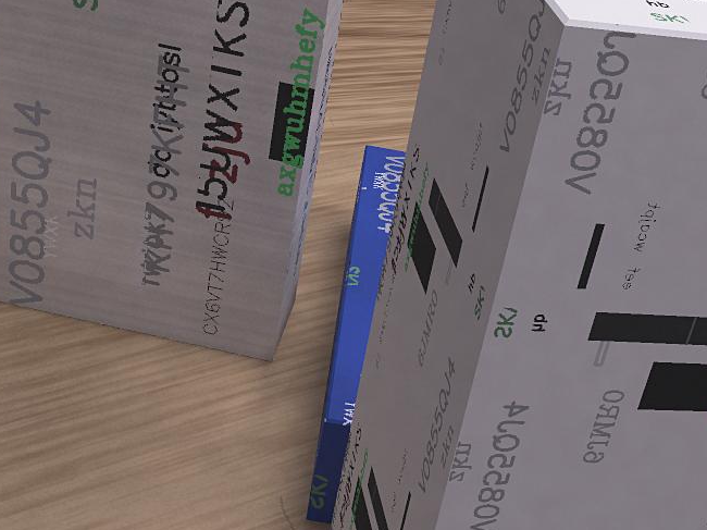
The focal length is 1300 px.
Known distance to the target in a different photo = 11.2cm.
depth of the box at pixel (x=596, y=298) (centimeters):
22.2
